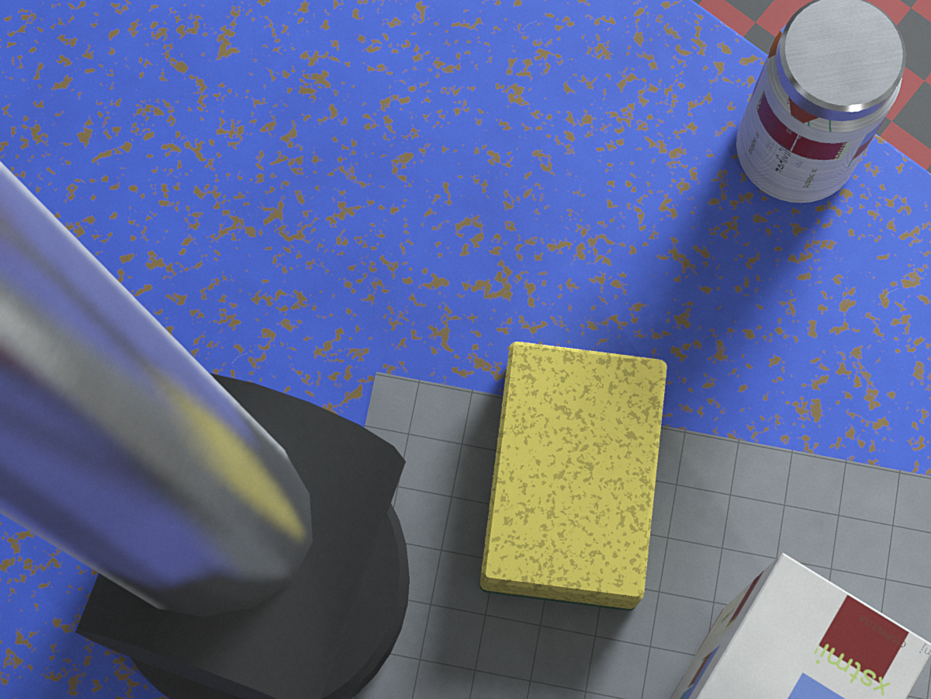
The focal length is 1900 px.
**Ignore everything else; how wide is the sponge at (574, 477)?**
about 7.4 centimetres

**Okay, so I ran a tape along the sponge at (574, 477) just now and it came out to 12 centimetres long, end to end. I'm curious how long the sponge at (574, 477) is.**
12 centimetres

